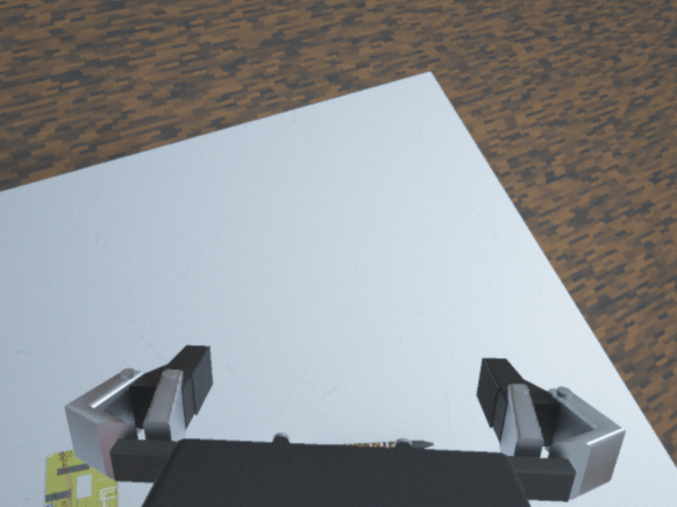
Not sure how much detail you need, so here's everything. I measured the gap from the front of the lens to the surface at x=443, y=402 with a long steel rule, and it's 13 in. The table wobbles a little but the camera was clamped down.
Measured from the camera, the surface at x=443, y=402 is 13 in away.
